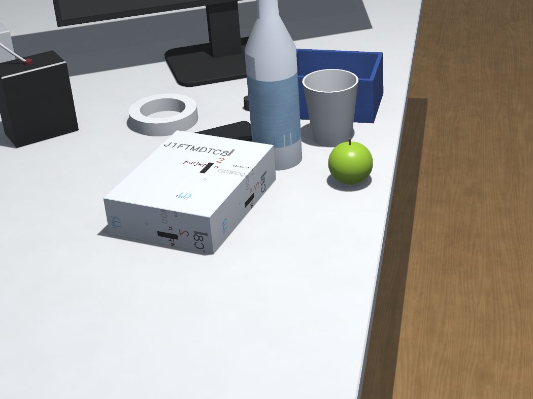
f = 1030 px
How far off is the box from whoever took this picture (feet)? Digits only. 4.7
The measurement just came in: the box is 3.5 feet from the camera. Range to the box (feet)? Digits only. 3.5
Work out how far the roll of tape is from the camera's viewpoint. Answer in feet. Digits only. 4.1
